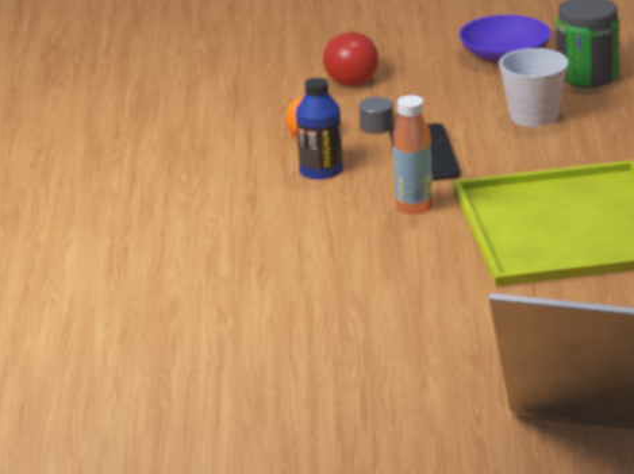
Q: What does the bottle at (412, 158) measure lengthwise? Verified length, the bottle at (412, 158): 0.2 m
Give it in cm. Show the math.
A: Actual size = 20.0 cm (from the question)
There's nothing to calculate: the length is 20.0 cm.
